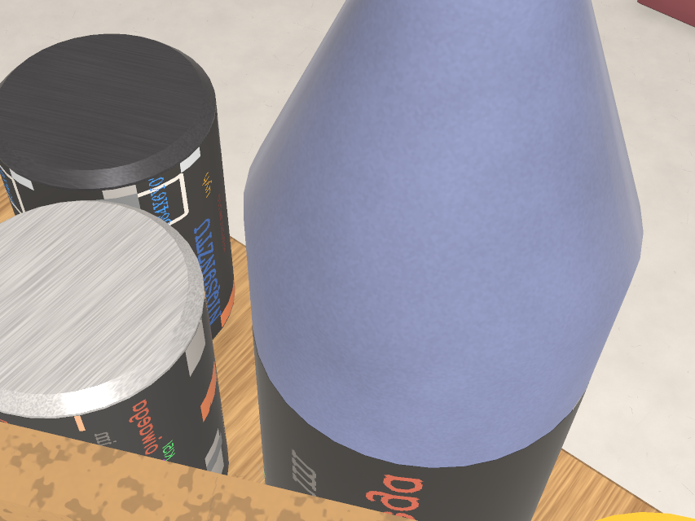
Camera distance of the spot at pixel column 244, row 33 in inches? 58.2 inches
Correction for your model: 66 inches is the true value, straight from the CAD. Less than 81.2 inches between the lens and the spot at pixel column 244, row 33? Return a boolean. true
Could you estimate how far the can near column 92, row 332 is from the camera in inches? 11.3 inches
